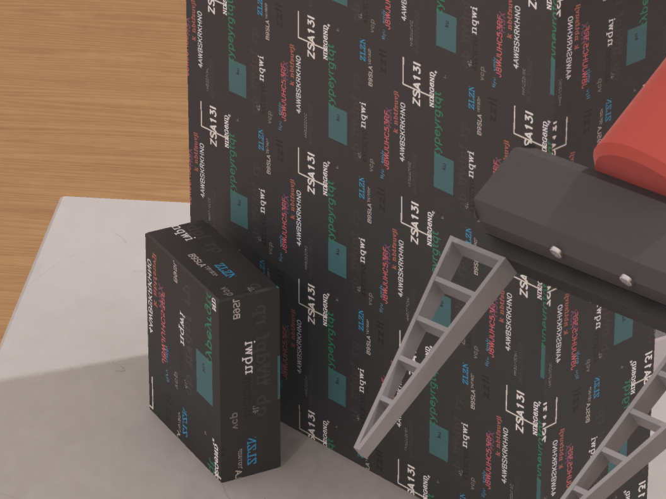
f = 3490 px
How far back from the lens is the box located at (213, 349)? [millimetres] 1359mm
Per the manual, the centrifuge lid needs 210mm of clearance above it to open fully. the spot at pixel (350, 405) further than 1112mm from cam yep
